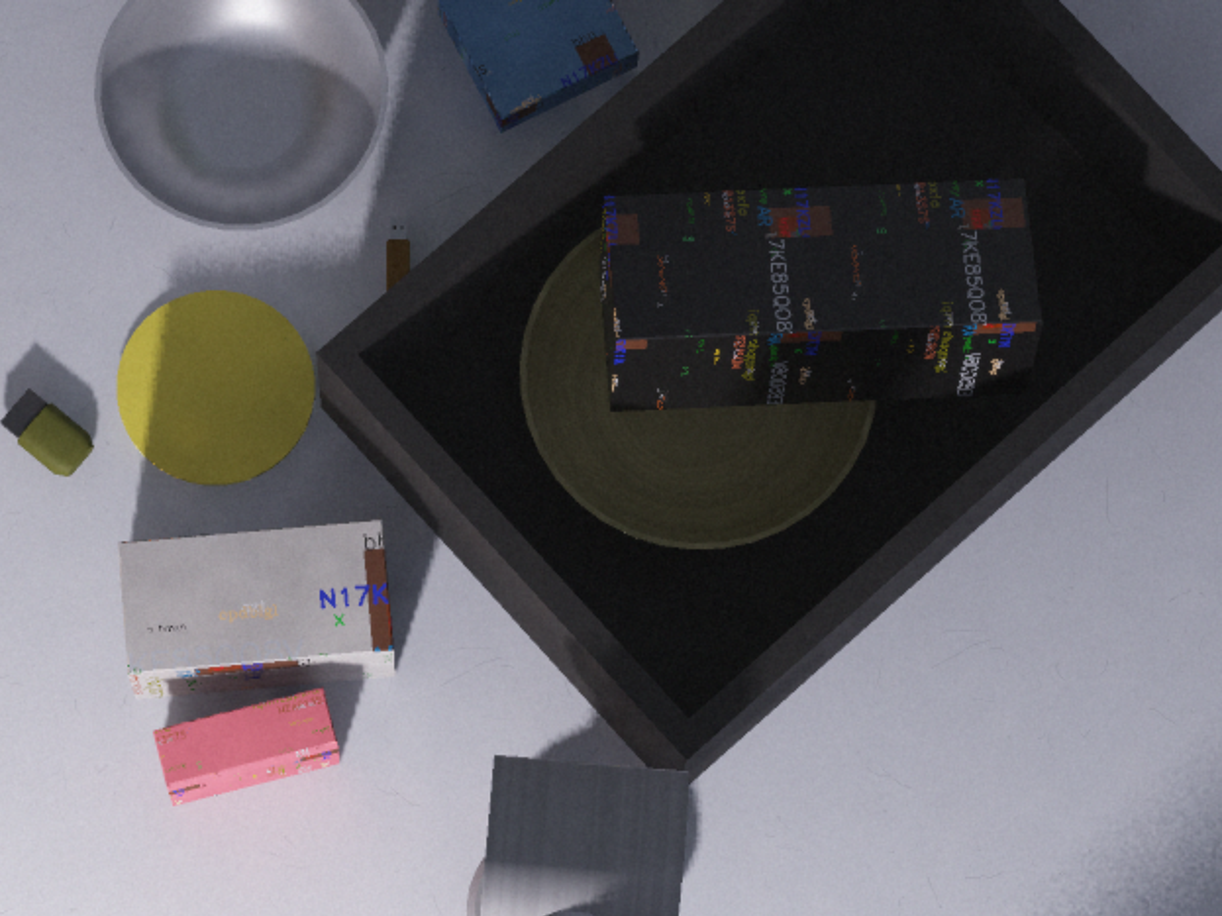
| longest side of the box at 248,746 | 0.08 metres |
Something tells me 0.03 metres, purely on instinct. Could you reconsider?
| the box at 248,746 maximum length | 0.08 metres |
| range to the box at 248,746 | 2.5 metres |
